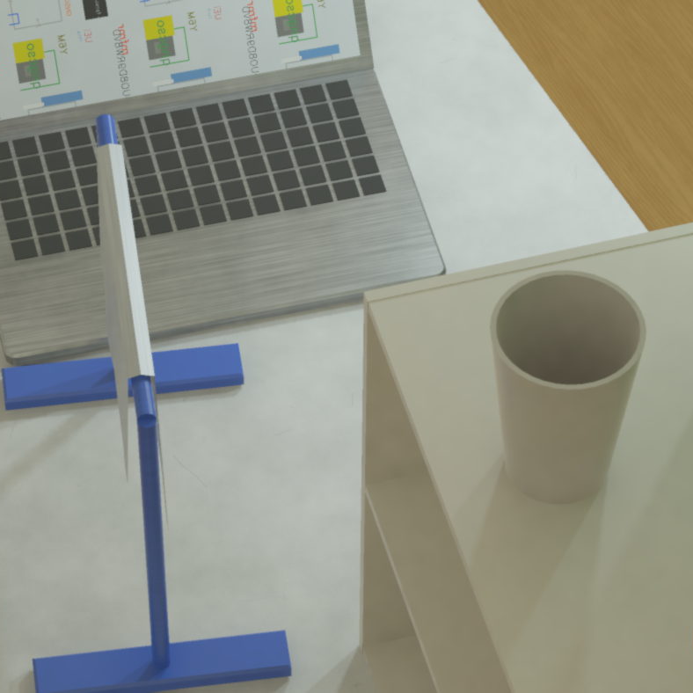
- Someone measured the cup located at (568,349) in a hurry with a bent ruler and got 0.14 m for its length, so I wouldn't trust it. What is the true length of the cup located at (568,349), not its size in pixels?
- ~0.13 m
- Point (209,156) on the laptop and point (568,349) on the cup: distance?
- ~0.67 m
